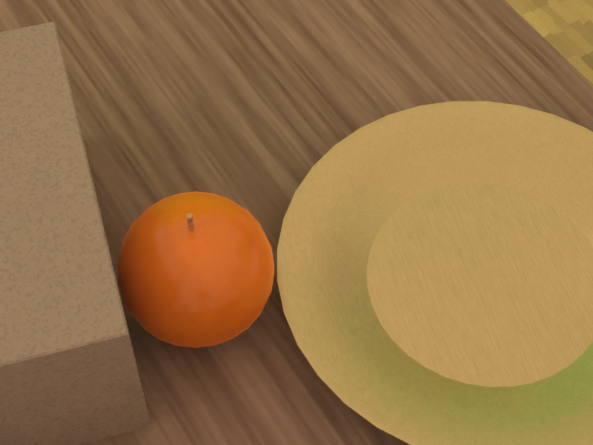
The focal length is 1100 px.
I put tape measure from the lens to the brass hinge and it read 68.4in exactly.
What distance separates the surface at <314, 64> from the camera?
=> roughly 24in
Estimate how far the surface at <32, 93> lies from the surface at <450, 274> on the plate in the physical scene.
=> roughly 8.3in
